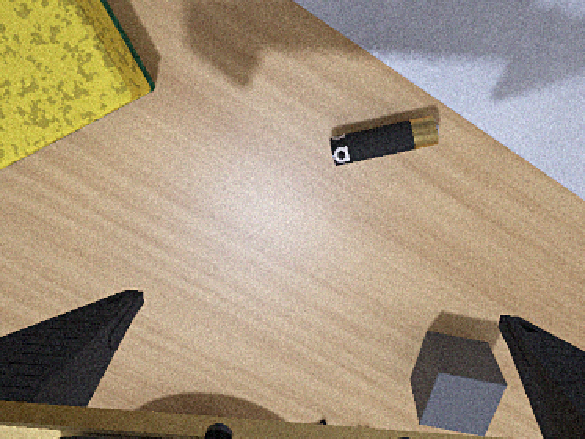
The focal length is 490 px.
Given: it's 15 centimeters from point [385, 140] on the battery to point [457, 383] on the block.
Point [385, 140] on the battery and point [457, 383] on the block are 15 centimeters apart.
